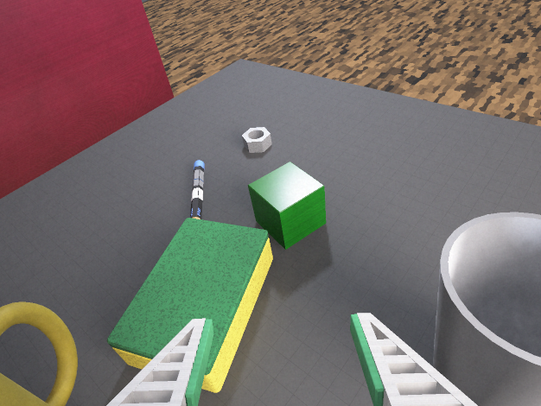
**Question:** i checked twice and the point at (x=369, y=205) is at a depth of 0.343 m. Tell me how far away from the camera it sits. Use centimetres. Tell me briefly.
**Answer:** 34.3 centimeters, as you mentioned.

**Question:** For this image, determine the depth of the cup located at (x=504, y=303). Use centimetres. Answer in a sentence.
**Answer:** It's 22 centimeters away.

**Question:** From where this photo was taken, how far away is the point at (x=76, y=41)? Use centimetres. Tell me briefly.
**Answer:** 67.4 centimeters from the camera.

